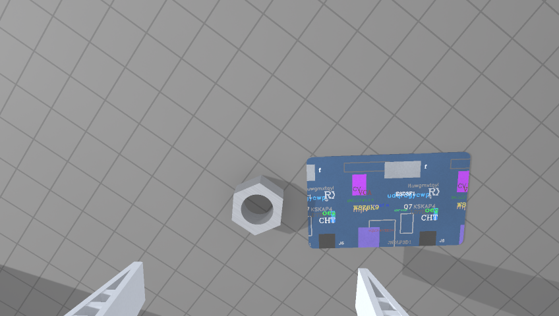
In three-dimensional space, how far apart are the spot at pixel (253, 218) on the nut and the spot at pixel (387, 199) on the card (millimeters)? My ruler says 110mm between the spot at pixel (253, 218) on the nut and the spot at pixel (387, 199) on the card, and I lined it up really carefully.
110mm
